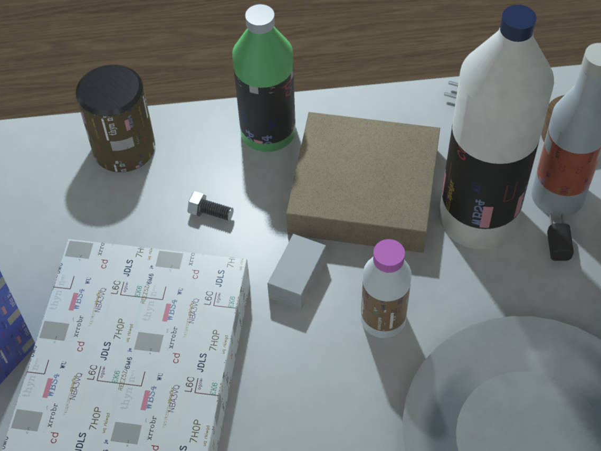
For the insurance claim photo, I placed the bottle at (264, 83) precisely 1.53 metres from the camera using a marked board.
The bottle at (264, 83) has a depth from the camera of 1.53 metres.
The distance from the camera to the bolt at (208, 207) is 1.58 metres.
